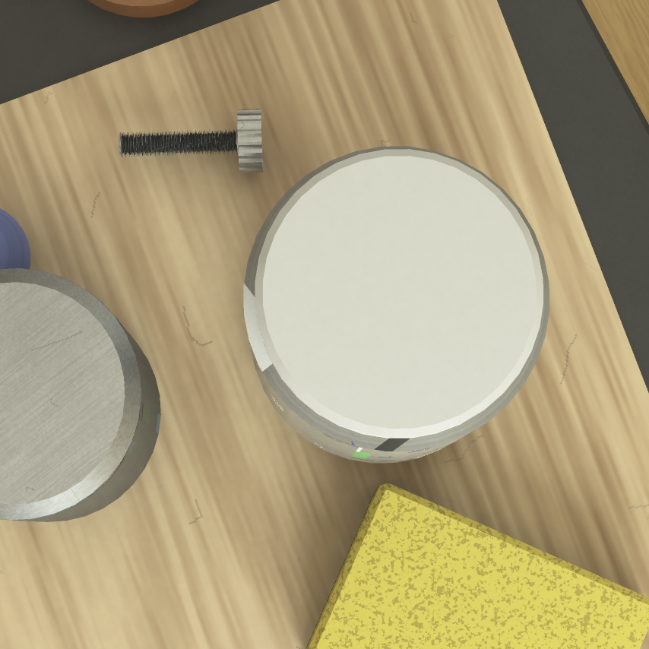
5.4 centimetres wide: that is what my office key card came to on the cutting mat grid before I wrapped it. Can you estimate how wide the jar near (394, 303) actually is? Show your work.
Depth: about 73.2 cm
Endpoints: (260, 380), (526, 220)
Size in the image = sqrt((526 - 260)^2 + (380 - 220)^2) = 310 px
Focal length: about 2880 px
True size = depth * size in the image / focal length = 73.2 * 310 / 2880 = 7.9 cm
